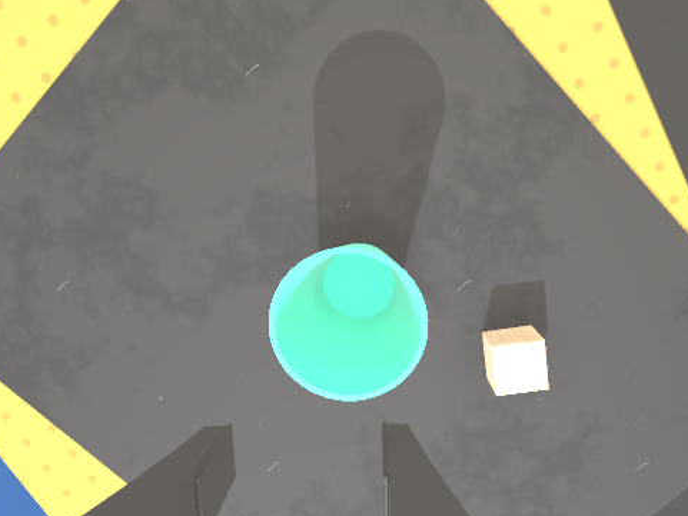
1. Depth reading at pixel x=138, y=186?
~37 centimeters
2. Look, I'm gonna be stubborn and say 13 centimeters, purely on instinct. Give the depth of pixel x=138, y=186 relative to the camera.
~37 centimeters
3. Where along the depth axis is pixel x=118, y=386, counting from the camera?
~39.3 centimeters
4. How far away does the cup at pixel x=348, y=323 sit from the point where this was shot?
~35.5 centimeters
